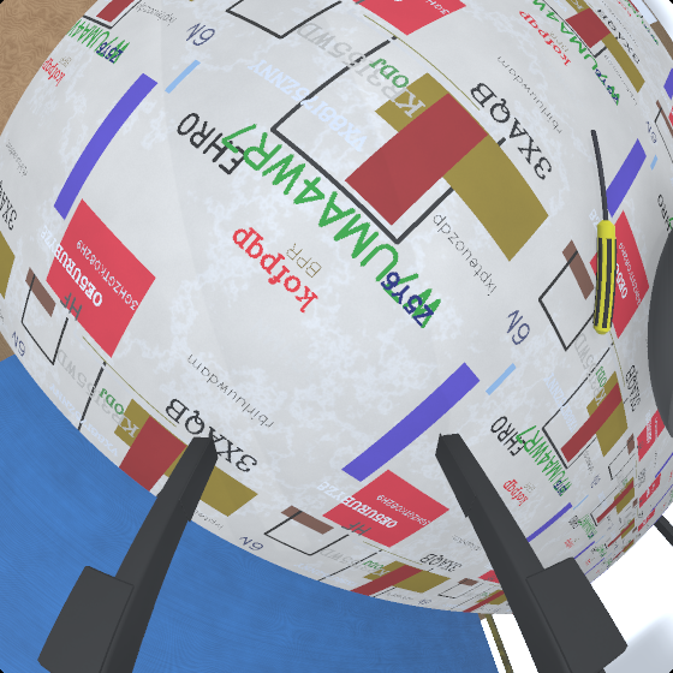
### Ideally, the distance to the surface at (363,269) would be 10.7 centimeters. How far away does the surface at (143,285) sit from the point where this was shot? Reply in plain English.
Roughly 11.3 centimeters.

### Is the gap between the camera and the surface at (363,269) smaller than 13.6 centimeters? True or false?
True

